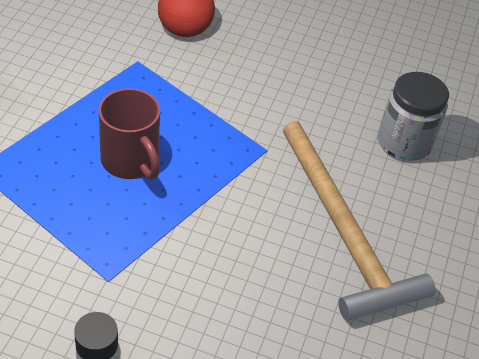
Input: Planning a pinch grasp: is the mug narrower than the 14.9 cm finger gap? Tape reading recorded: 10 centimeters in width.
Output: Yes
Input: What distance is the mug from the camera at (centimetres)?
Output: 150.9
